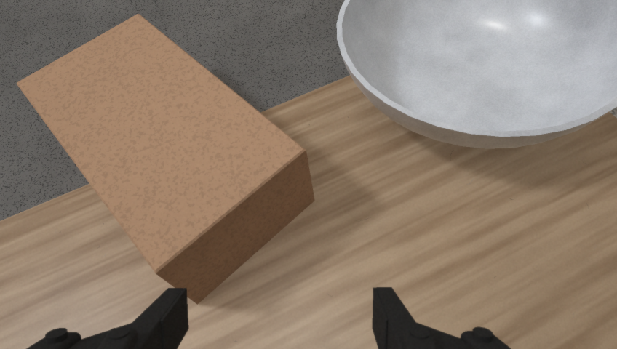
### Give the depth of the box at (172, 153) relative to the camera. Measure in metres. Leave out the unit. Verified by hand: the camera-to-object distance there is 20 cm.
0.2

